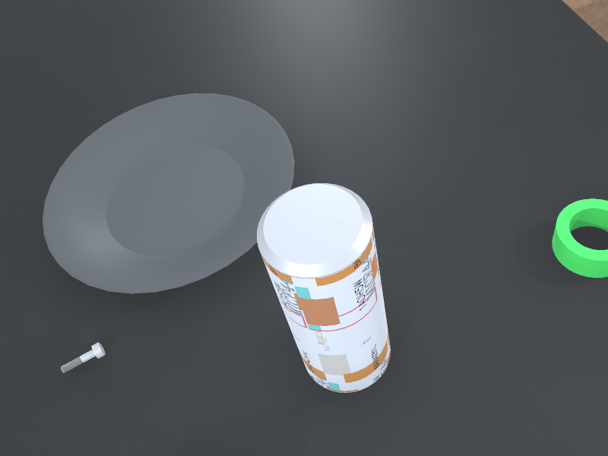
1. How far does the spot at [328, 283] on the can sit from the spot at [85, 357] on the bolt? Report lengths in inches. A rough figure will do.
Approximately 8 in.
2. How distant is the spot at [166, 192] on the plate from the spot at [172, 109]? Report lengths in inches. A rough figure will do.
Approximately 3 in.
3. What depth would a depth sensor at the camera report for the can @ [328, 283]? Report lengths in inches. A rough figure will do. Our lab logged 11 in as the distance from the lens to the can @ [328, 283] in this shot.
11 in.
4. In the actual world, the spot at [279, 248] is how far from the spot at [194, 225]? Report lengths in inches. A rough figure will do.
Approximately 8 in.
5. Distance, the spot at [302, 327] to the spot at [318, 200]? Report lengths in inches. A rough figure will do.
Approximately 3 in.
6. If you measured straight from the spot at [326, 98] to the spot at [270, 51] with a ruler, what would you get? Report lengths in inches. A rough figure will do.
Approximately 3 in.
